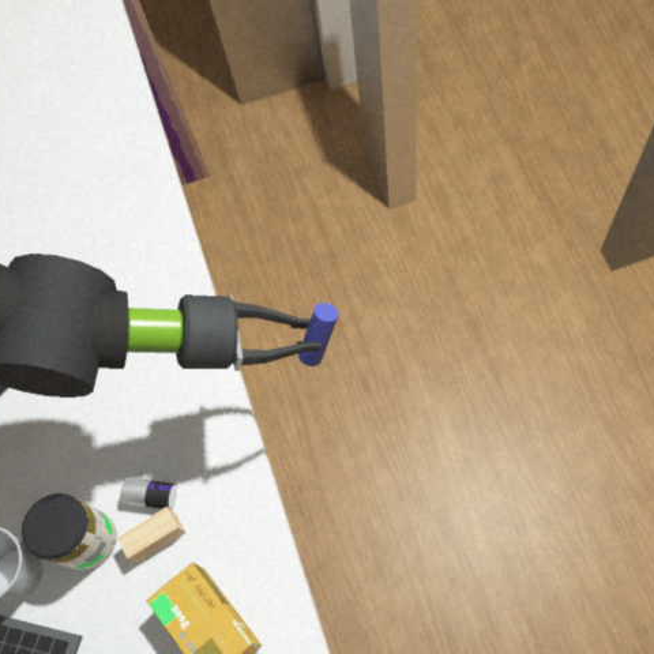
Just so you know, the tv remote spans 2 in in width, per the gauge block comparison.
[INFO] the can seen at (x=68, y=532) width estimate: 3 in
